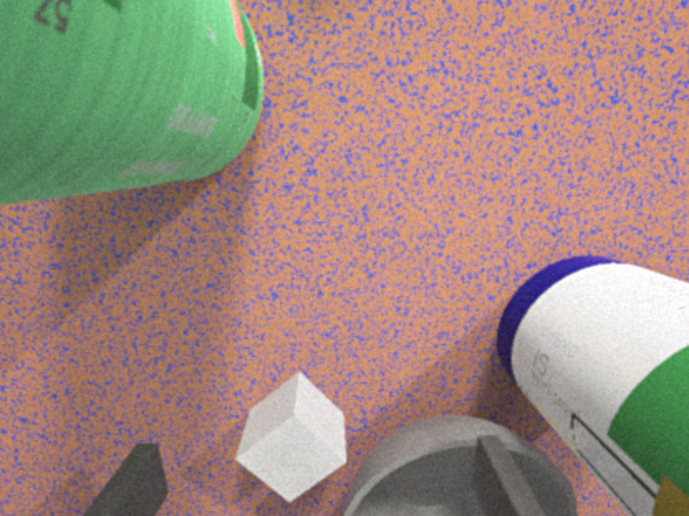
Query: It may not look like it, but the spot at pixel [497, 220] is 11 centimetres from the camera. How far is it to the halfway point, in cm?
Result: Going by the figure you gave, it's 5.5 cm.
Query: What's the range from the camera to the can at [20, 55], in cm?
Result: 2.5 cm from the camera.
